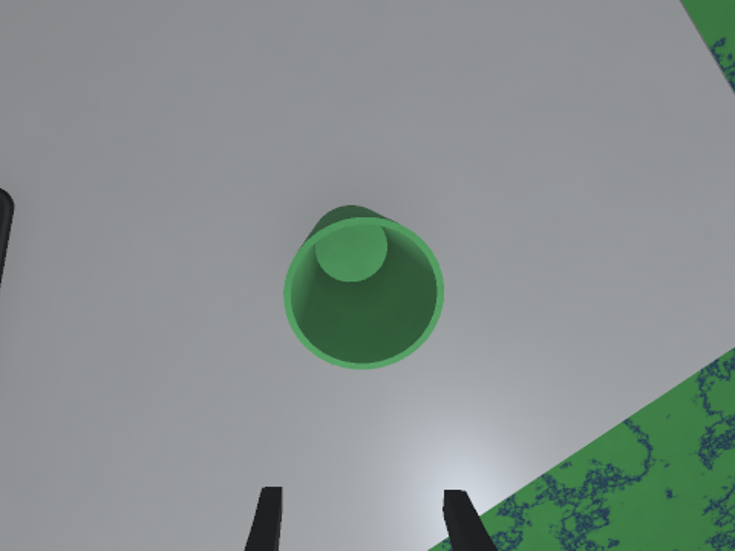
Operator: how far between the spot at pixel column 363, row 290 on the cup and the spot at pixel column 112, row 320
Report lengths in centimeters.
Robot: Approximately 15 cm.
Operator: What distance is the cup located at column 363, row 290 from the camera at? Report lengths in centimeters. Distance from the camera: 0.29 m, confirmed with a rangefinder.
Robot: 29 cm.
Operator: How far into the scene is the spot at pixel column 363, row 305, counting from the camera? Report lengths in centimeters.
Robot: Approximately 27.4 cm.
